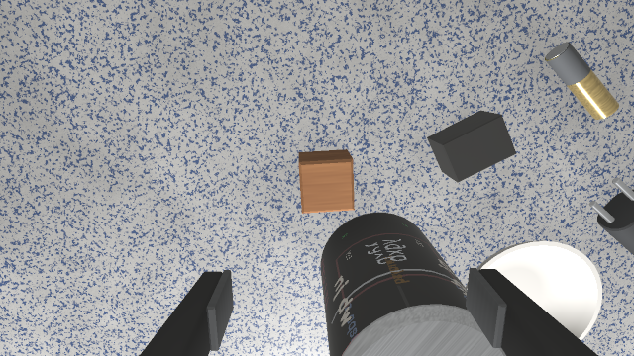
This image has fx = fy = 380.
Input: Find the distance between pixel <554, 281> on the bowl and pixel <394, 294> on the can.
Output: approx. 6.7 inches
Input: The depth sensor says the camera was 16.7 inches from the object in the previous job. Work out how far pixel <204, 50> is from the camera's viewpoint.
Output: approx. 8.5 inches
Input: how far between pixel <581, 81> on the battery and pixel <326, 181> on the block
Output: approx. 6.2 inches
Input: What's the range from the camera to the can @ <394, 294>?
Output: approx. 6.1 inches
